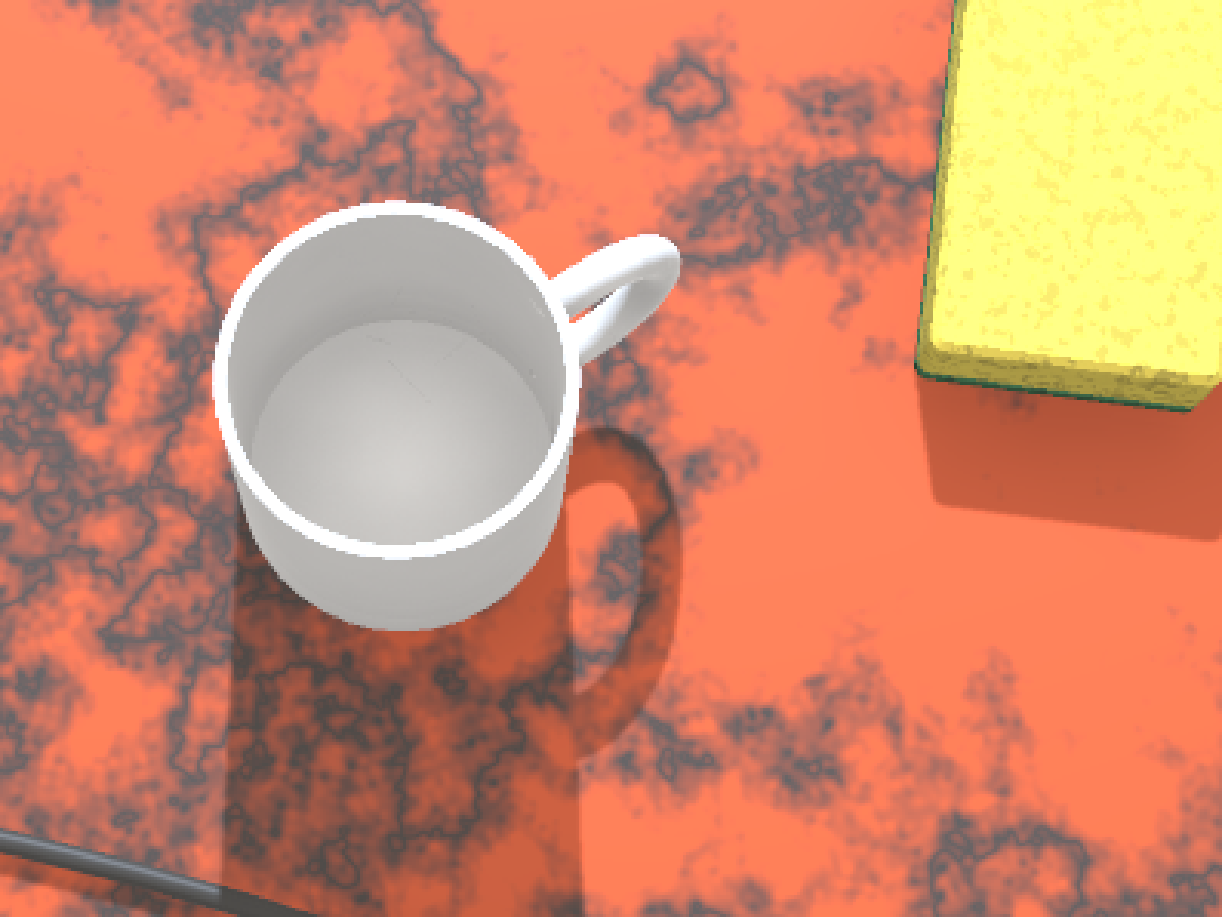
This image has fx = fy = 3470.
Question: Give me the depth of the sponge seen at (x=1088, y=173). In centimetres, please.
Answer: 85.2 cm

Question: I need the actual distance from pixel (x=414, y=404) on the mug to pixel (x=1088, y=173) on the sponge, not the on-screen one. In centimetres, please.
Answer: 17.6 cm

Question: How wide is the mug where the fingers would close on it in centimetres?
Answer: 8.4 cm

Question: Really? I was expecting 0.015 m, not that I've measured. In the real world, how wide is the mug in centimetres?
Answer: 8.4 cm

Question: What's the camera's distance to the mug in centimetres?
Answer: 87.6 cm

